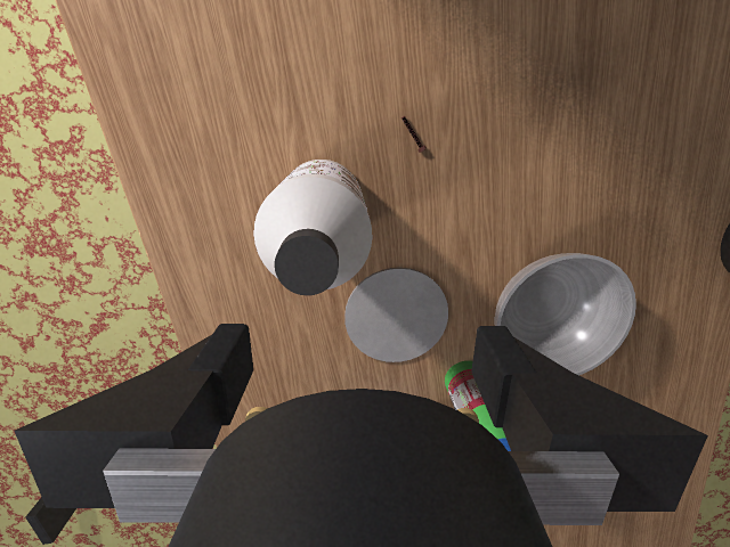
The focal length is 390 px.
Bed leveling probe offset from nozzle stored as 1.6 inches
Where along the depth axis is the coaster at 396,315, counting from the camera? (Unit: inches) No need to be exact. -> 15 inches
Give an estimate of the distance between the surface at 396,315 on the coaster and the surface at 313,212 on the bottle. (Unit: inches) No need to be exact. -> 8 inches
